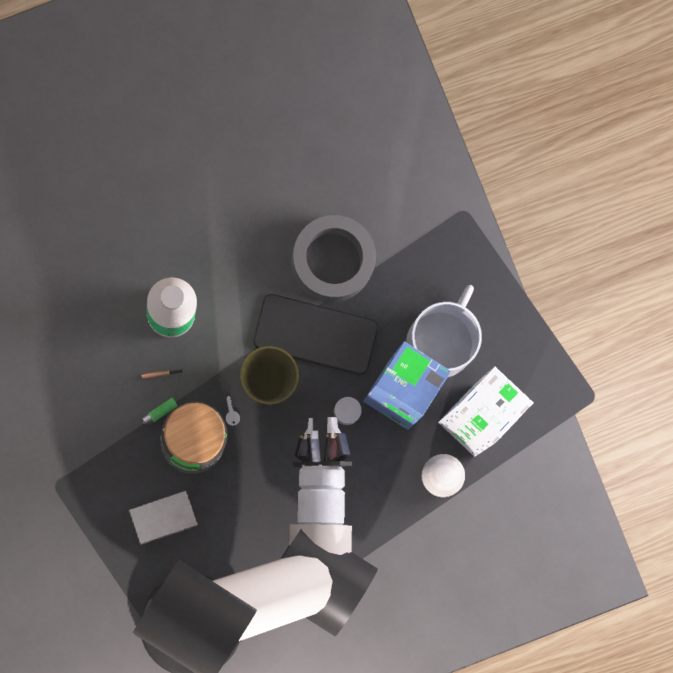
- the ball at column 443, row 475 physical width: 0.06 metres
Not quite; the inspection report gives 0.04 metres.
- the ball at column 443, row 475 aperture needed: 0.04 metres
